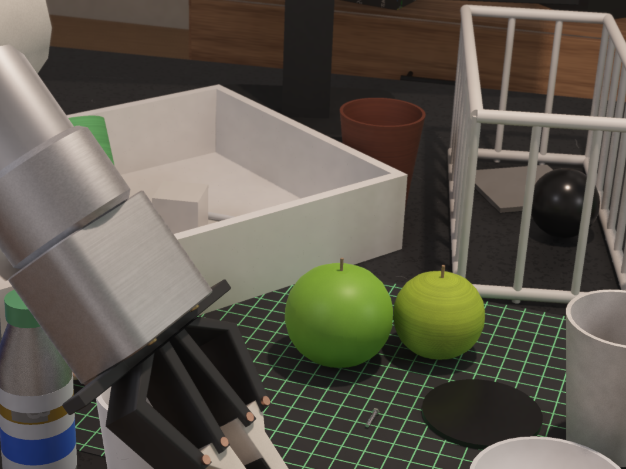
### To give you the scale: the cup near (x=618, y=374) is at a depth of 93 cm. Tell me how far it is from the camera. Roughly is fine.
93 cm.

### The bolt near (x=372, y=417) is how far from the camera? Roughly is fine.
Roughly 102 cm.

